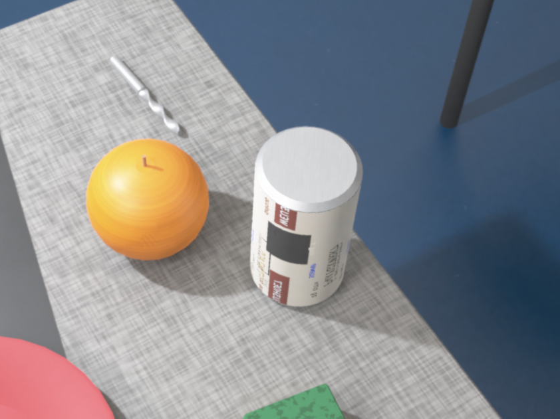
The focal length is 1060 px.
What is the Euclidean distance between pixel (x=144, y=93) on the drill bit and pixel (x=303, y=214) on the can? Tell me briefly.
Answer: 244 millimeters
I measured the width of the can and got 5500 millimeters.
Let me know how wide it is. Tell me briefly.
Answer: It looks closer to 64 millimeters, so I'd double-check that 5500 millimeters.
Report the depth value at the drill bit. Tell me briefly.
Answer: About 827 millimeters.
